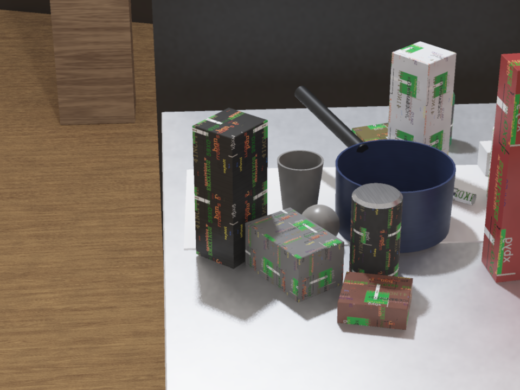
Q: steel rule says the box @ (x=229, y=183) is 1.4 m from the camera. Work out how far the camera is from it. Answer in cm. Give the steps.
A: Distance from the camera ≈ 140.0 cm (from the question)
Answer: 140.0 cm
